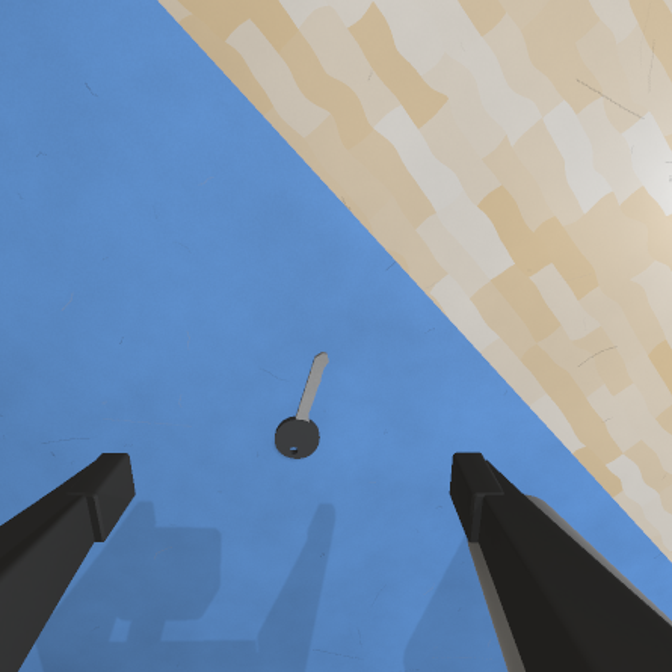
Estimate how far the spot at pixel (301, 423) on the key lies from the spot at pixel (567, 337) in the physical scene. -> Straight line: 5.1 inches.
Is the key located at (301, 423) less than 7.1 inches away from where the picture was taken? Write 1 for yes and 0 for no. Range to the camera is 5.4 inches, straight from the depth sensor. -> 1
